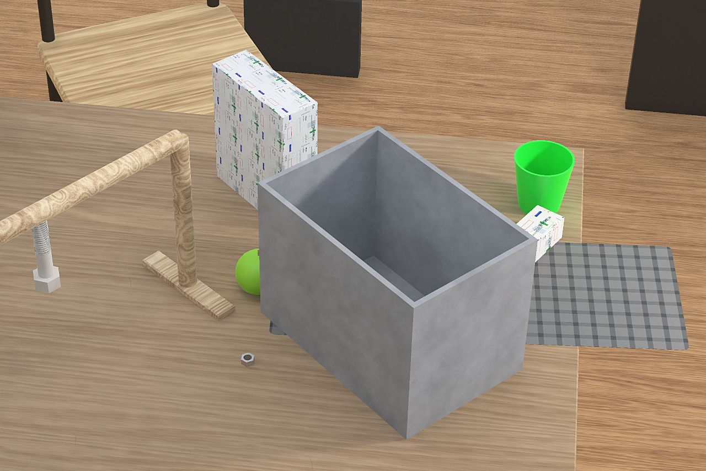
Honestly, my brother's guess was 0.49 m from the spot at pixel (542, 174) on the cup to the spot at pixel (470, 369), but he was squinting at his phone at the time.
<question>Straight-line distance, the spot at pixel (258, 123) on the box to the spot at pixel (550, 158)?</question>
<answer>approximately 0.44 m</answer>
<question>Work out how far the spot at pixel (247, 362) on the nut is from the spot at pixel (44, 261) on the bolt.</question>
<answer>approximately 0.3 m</answer>
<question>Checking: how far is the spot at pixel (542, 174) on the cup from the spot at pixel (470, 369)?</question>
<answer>approximately 0.46 m</answer>
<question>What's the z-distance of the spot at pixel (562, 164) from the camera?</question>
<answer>approximately 2.33 m</answer>
